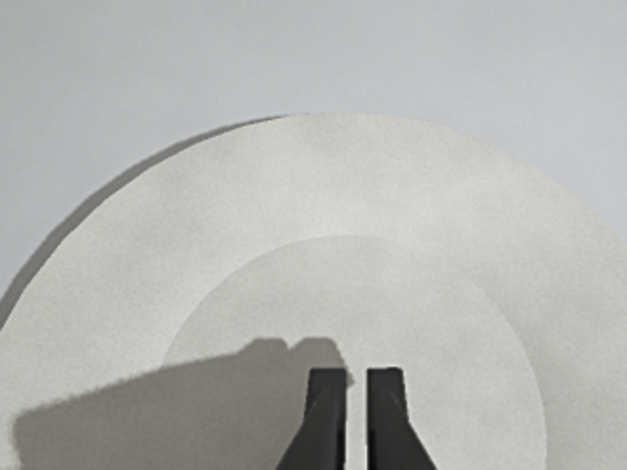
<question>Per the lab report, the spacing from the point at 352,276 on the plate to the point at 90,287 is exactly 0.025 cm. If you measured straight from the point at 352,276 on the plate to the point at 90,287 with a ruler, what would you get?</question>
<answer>It looks closer to 7.6 cm, so I'd double-check that 0.025 cm.</answer>
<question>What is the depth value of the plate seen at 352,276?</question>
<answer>18 cm from the camera.</answer>
